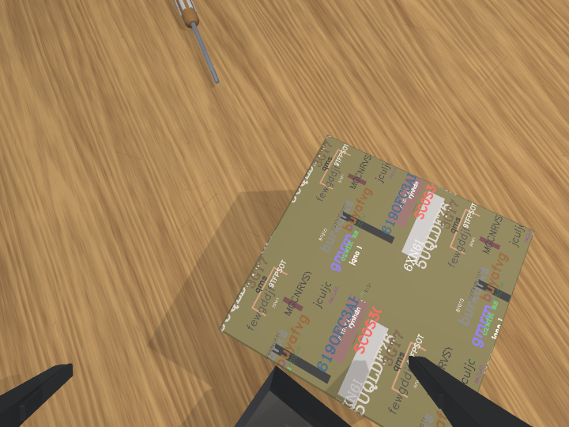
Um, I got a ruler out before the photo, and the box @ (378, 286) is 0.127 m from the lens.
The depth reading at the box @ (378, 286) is 0.127 m.
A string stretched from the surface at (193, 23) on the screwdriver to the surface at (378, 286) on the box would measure 0.239 m.
